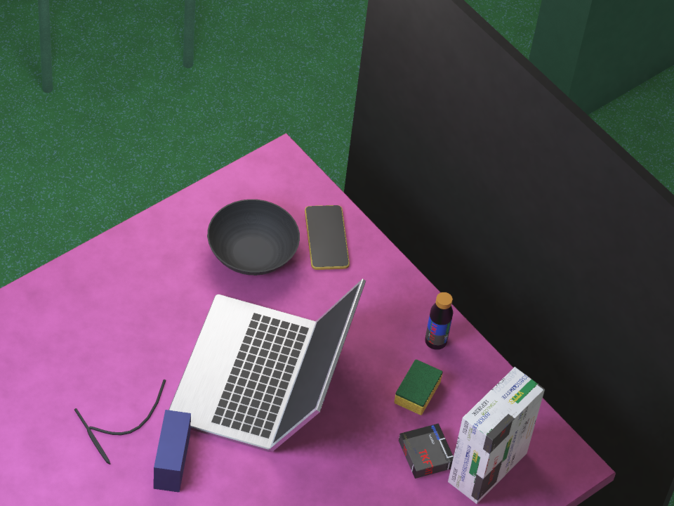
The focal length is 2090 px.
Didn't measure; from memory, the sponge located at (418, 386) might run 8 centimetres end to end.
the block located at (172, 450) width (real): 5 centimetres
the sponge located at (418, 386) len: 9 centimetres
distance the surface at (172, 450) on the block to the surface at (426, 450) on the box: 47 centimetres
